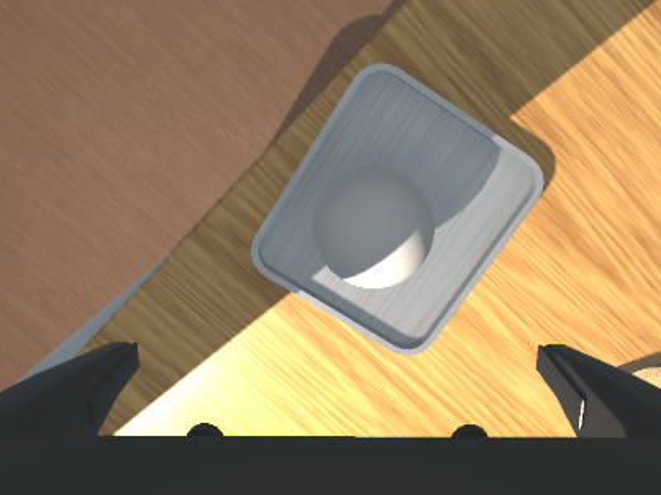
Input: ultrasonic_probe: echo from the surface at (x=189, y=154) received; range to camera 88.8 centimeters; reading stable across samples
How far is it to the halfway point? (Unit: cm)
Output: 44.4 centimeters.
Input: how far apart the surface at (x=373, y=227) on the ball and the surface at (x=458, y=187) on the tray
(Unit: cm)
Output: About 6.7 centimeters.
